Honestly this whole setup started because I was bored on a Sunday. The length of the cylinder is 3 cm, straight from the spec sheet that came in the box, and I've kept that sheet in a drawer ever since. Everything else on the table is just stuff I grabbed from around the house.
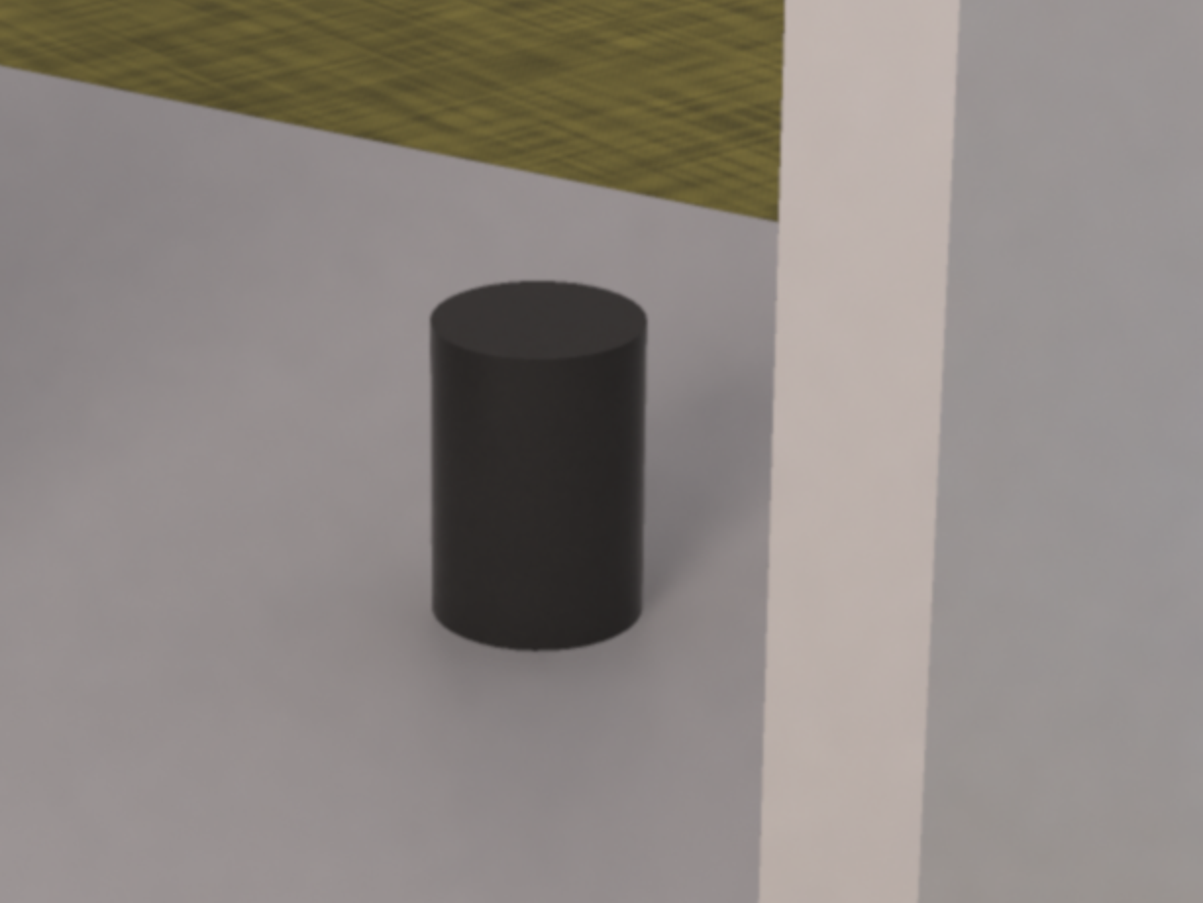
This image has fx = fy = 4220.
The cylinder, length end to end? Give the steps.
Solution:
Real size = 3.0 cm (given)
So the length is 3.0 cm.
